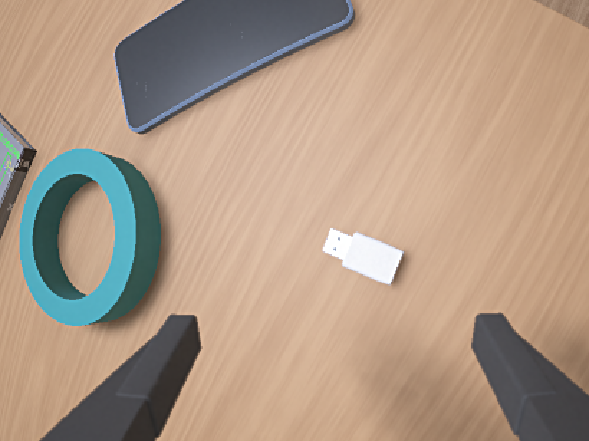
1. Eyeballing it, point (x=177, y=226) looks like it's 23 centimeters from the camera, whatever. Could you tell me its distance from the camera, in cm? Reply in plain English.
Around 26 centimeters.
